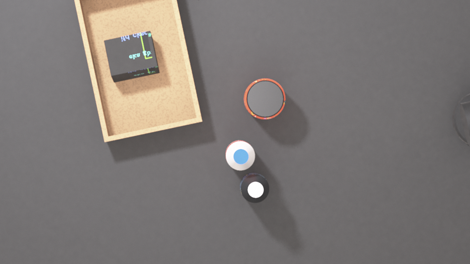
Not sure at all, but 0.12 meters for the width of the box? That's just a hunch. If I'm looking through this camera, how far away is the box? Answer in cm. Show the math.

Physical size ≈ 9.6 cm
Edge pixels: (108, 61), (155, 51)
Size in pixels = √((155 − 108)² + (61 − 51)²) = 48 px
Focal length ≈ 2000 px
Depth = focal length × physical size ÷ size in pixels = 2000 × 9.6 ÷ 48 = 400.0 cm
